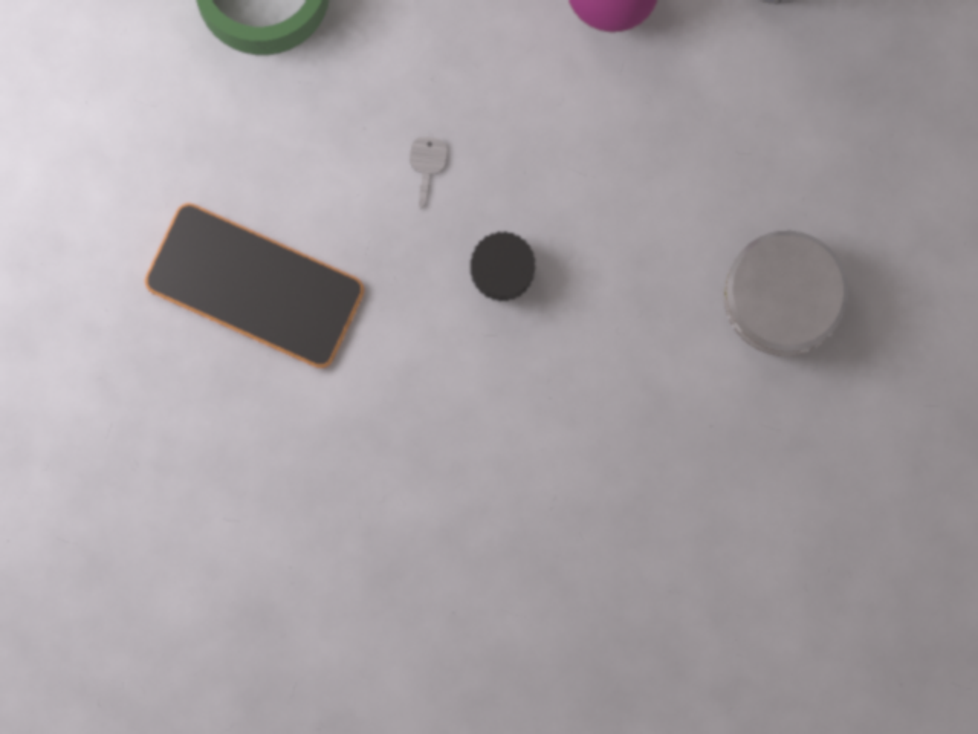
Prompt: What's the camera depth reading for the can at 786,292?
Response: 2.31 m

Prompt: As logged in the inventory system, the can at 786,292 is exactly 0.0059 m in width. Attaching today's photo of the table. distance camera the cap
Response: 2.32 m

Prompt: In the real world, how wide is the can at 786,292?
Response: I think there's been a mix-up: it looks like 0.09 m, not 0.0059 m.

